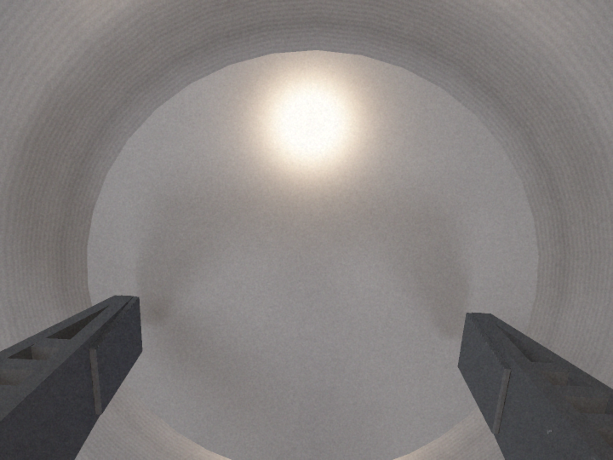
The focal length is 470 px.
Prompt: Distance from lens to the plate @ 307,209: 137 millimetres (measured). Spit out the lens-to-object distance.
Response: The plate @ 307,209 sits 137 millimetres from the camera.

